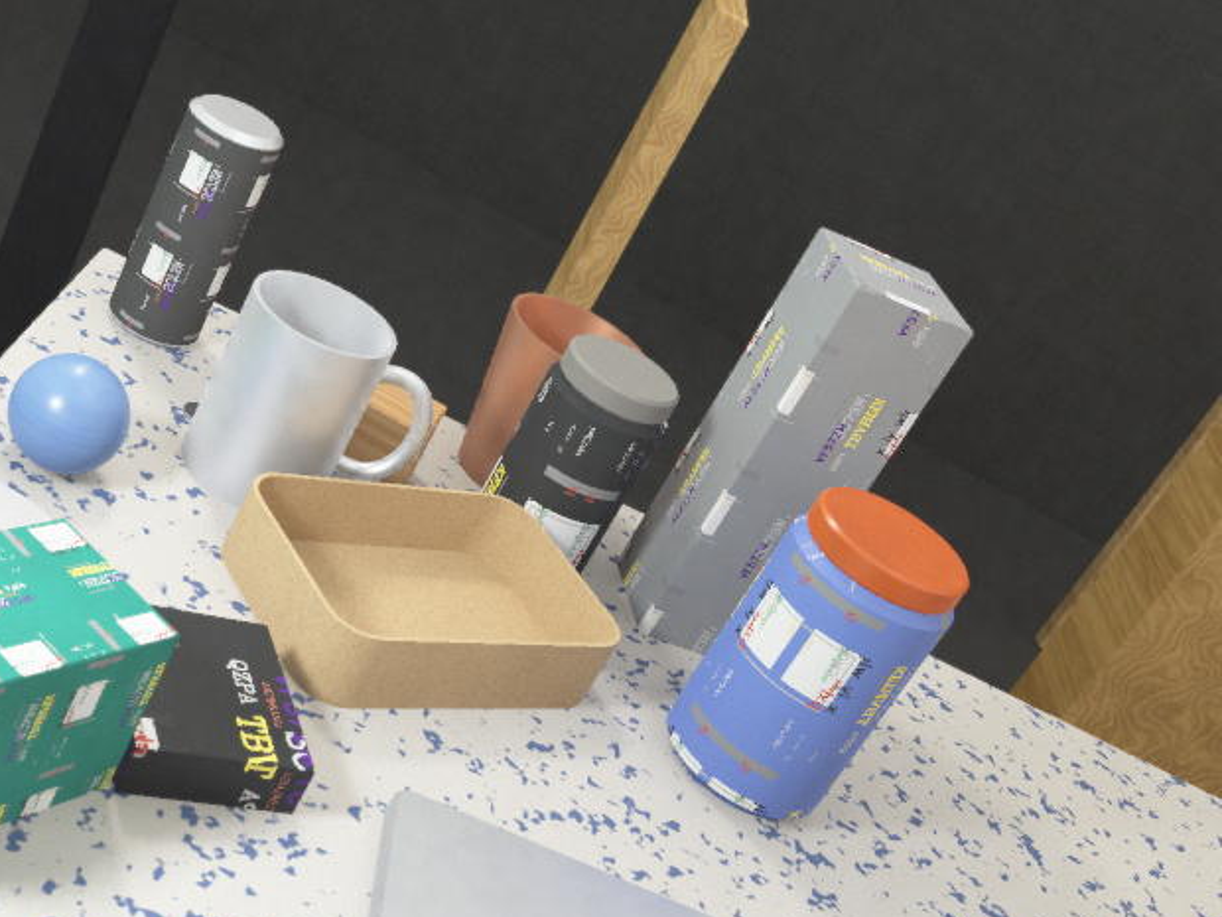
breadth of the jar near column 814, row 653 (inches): 3.3
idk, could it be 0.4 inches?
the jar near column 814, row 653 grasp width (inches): 3.3
